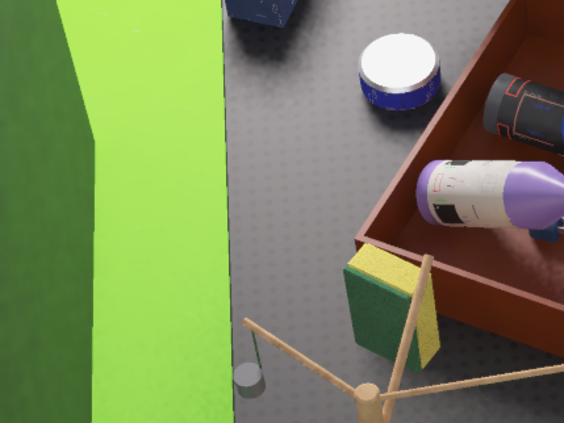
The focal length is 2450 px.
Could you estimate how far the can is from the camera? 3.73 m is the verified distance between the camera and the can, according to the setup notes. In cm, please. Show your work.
Depth = 373.0 cm (your figure)
Answer: 373.0 cm
